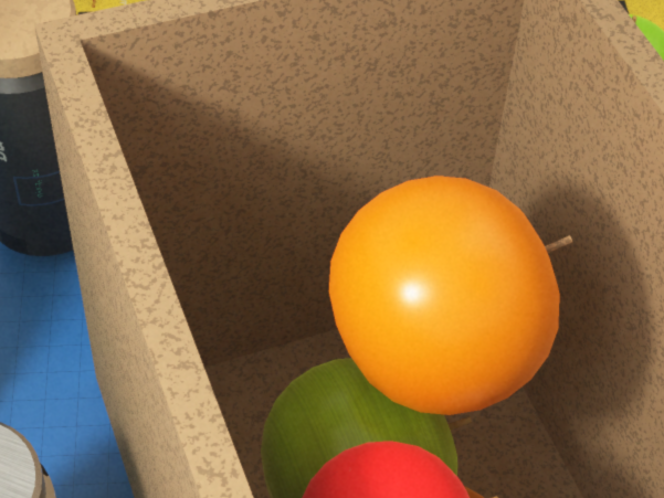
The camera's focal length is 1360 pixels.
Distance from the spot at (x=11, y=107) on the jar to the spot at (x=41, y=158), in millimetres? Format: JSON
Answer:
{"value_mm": 35}
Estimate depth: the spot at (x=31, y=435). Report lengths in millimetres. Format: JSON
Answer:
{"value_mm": 619}
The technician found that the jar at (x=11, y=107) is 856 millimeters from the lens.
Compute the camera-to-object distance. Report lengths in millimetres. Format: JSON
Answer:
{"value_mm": 856}
